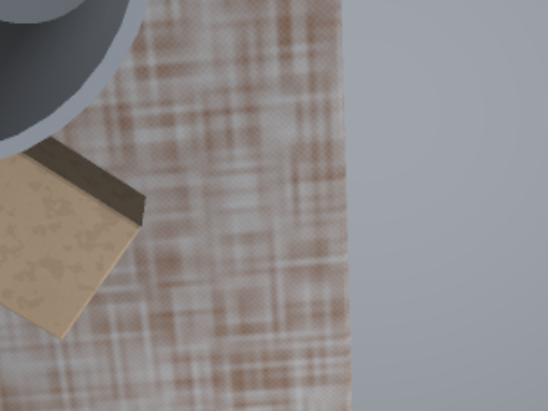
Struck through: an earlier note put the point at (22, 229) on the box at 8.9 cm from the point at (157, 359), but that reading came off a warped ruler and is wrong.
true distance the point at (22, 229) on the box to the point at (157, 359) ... 7.3 cm.
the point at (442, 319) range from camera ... 113.6 cm.
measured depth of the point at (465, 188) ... 107.1 cm.
